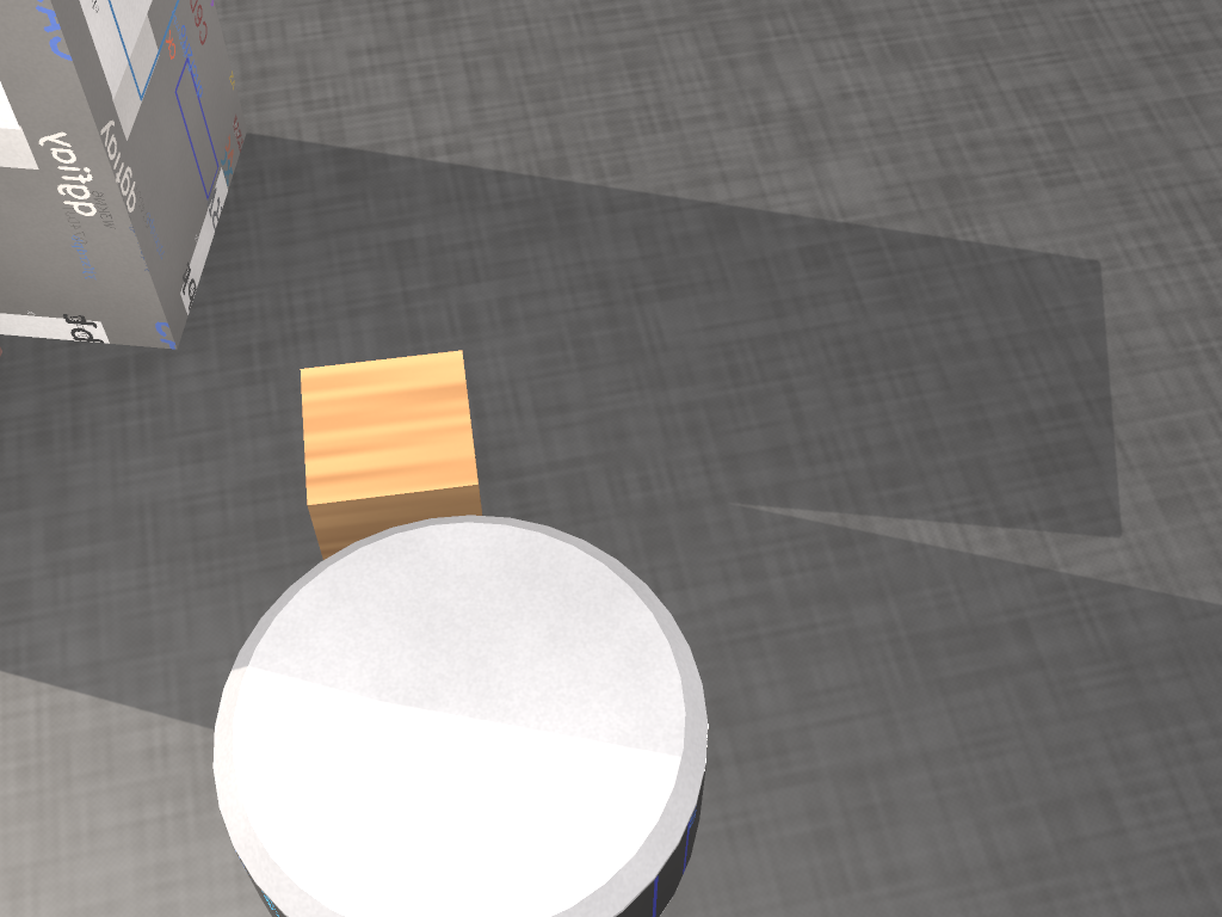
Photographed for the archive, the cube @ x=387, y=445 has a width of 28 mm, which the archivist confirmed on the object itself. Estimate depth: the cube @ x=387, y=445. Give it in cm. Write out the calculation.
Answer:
Actual span = 2.8 cm, as given
Opposite edges: (306, 465), (473, 444)
Span in the image = sqrt((473 - 306)^2 + (465 - 444)^2) = 168 px
Focal length ≈ 1630 px
Distance from the camera = focal length * actual span / span in the image = 1630 * 2.8 / 168 = 27.2 cm
